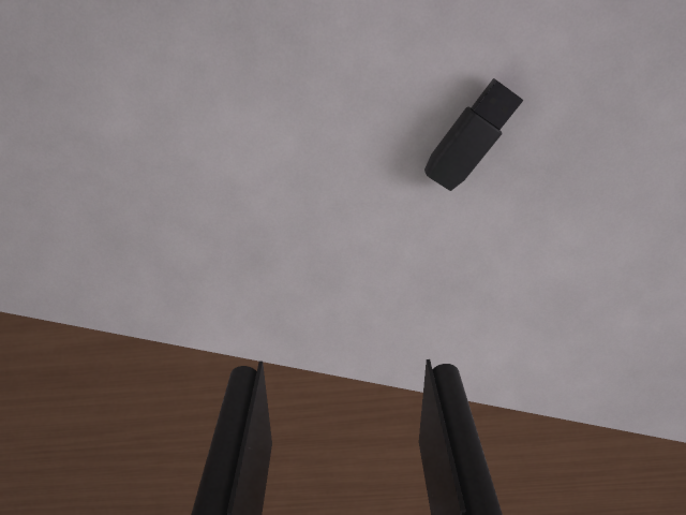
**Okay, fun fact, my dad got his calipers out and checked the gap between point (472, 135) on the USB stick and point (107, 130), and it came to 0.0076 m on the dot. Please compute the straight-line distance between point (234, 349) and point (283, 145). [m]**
0.102 m

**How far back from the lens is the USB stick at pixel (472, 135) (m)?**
0.169 m

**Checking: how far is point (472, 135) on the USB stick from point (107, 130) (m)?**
I think there's been a mix-up: it looks like 0.13 m, not 0.0076 m.

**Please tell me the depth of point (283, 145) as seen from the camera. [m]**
0.182 m

